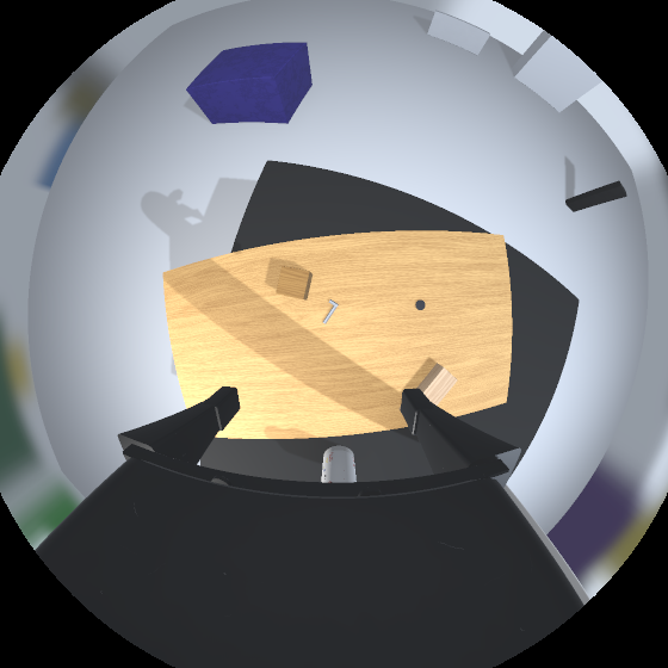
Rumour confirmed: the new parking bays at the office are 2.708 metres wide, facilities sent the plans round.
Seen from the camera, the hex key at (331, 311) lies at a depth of 0.369 metres.
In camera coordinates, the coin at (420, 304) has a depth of 0.368 metres.
